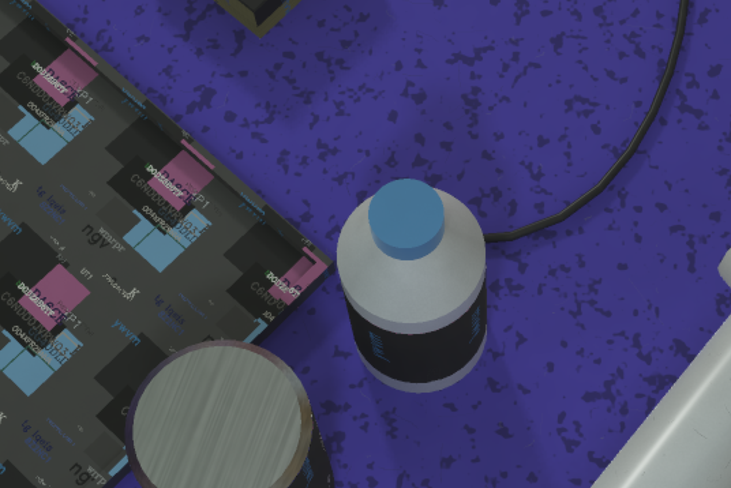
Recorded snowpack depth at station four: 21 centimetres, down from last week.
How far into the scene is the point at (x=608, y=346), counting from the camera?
80.9 centimetres.

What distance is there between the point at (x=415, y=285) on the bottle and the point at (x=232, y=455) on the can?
9.9 centimetres.

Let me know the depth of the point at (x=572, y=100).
85.9 centimetres.

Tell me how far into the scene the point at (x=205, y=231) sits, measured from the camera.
84.2 centimetres.

